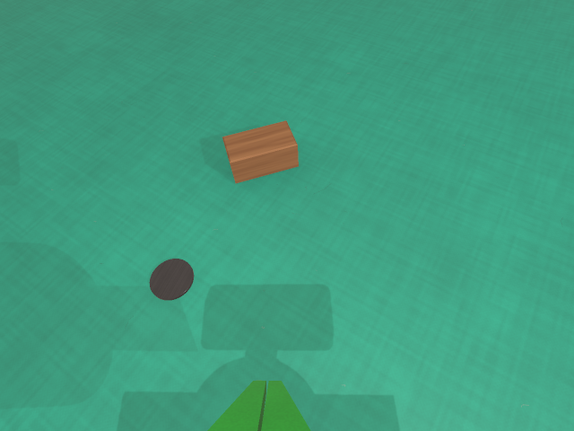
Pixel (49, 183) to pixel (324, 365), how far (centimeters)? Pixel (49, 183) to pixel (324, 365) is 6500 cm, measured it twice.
I think there's been a mix-up: it looks like 21.6 cm, not 6500 cm.
